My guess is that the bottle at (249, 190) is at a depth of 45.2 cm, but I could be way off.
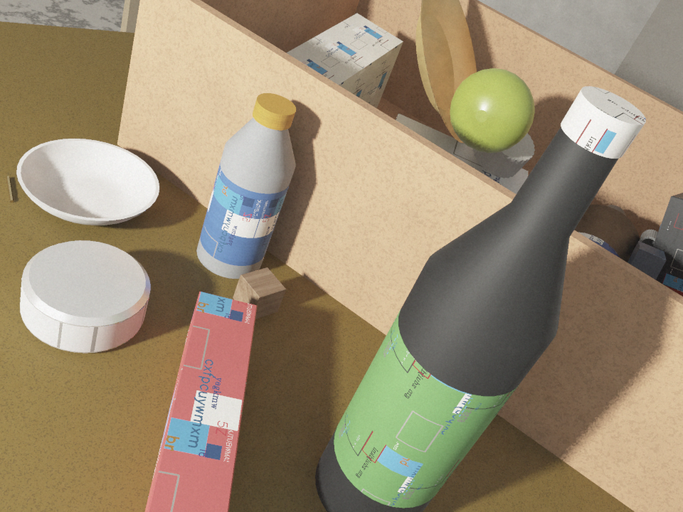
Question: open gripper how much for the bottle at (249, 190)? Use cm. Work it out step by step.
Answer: Depth ≈ 54.5 cm
Opposite edges: (217, 174), (284, 197)
Span in the image = √((284 - 217)² + (197 - 174)²) = 71 px
Focal length ≈ 700 px
Actual span = depth × span in the image / focal length = 54.5 × 71 / 700 = 5.5 cm
